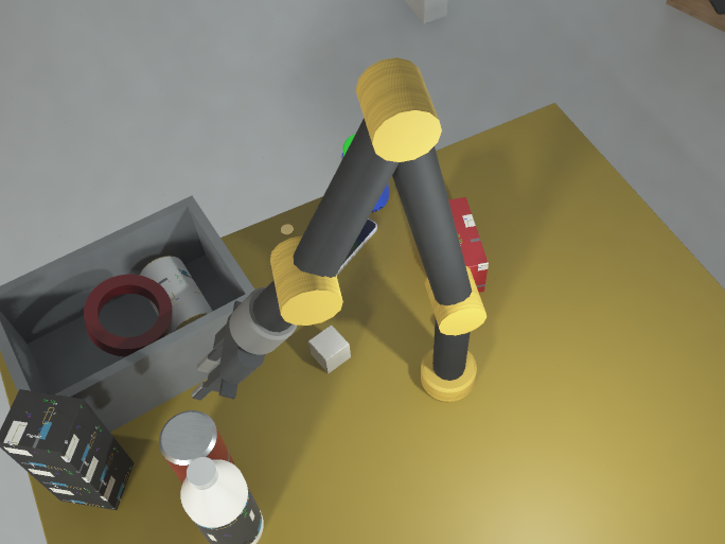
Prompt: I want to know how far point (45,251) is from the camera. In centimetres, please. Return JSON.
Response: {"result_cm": 216.4}

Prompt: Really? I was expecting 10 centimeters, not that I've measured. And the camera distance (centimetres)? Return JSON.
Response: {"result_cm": 216.4}

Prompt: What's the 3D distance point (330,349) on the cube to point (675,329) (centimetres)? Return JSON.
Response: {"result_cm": 48.4}

